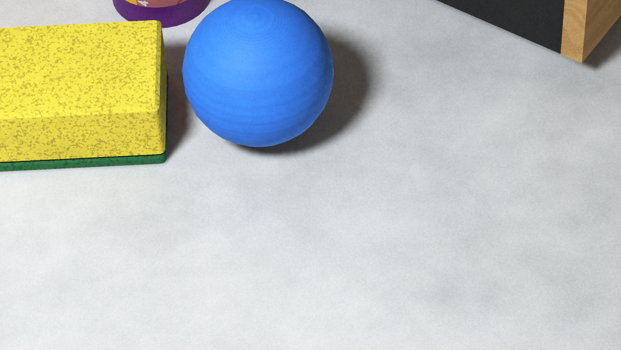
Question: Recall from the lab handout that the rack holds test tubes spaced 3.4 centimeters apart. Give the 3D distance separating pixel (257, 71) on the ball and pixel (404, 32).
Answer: About 12.7 centimeters.

